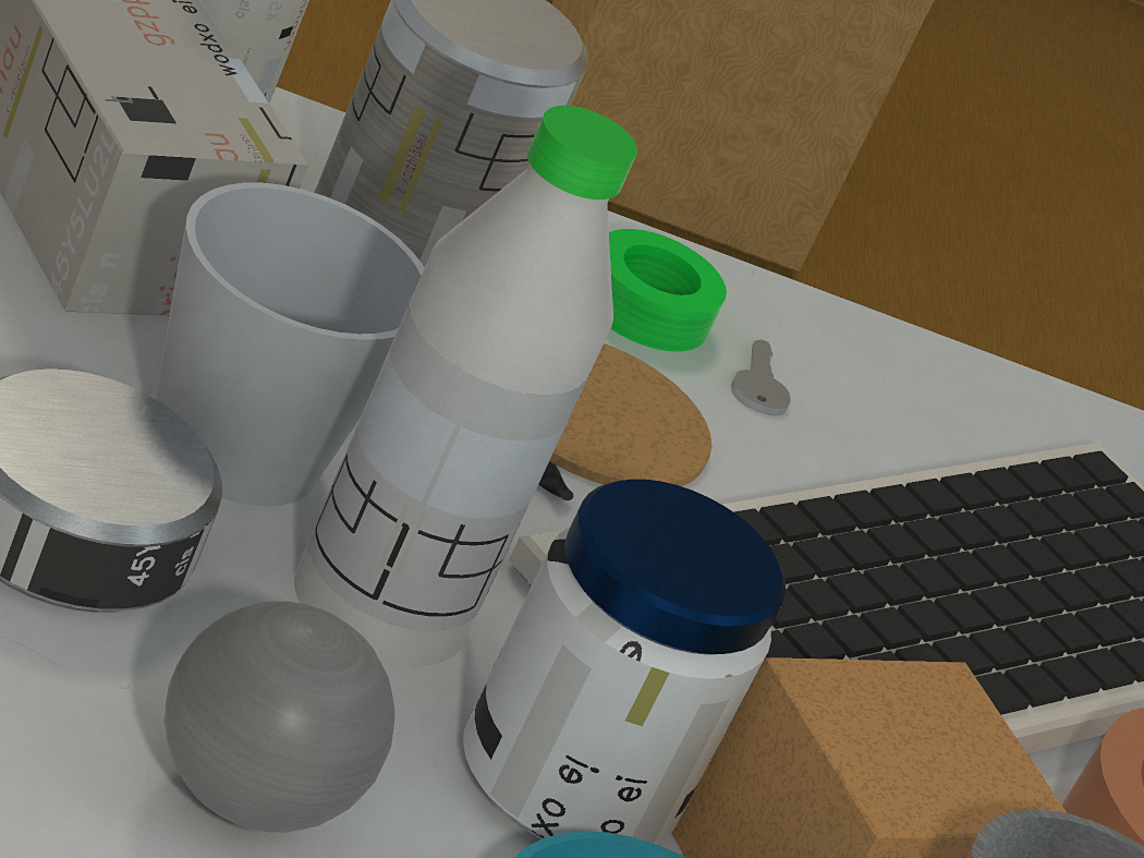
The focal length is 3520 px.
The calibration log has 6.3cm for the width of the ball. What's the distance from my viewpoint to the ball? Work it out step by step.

Physical size = 6.3 cm (from the question)
Edges: (167, 739), (391, 694)
Size in the image = sqrt((391 - 167)**2 + (739 - 694)**2) = 228 px
Depth = focal length * physical size / size in the image = 3520 * 6.3 / 228 = 97.3 cm
